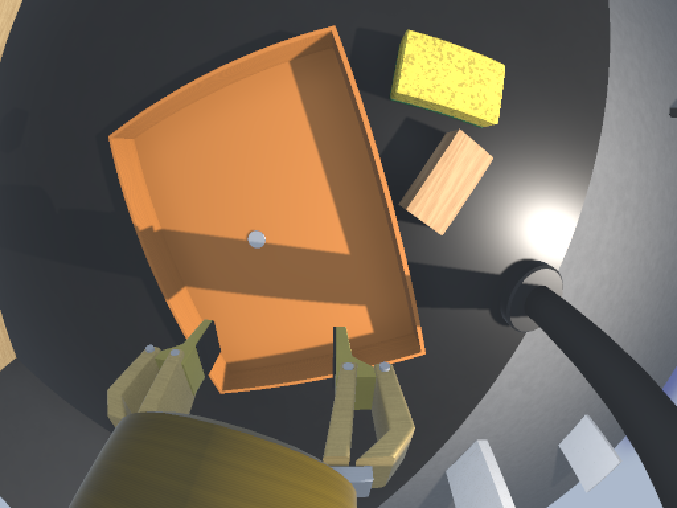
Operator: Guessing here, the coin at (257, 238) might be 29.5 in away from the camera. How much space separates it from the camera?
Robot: 10.8 in
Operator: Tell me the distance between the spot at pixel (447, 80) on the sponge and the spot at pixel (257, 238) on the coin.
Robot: 9.2 in
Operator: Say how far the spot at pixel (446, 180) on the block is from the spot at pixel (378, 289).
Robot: 5.1 in
